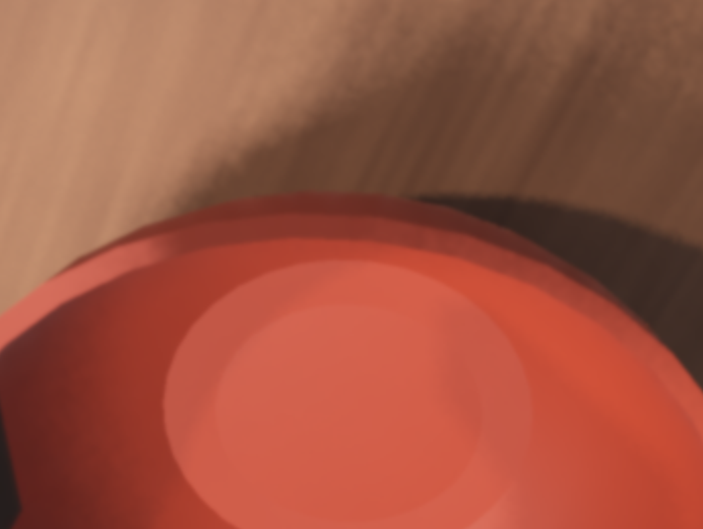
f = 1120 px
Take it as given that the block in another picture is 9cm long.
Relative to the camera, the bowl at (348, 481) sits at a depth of 19cm.
